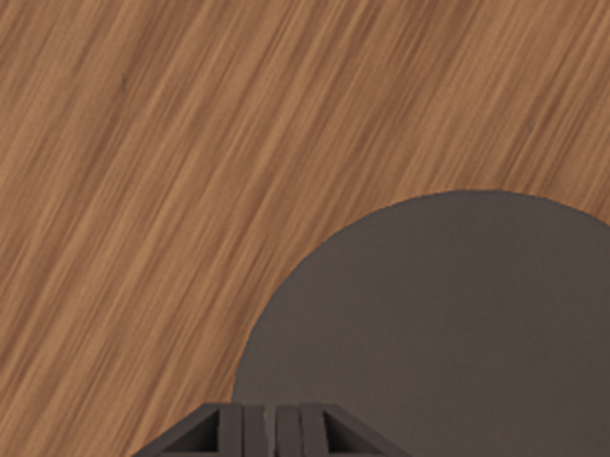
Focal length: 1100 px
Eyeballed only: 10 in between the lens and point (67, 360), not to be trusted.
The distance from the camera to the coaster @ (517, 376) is 8 in.
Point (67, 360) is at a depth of 8 in.
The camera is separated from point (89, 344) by 8 in.
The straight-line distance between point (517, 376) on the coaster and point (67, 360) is 3 in.
